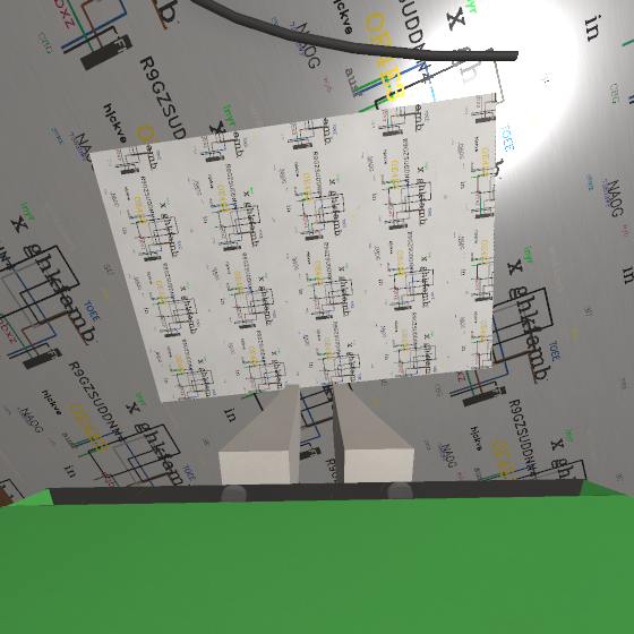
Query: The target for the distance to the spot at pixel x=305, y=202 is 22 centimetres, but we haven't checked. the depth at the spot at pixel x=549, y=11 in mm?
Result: 218
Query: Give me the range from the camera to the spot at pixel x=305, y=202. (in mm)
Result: 254
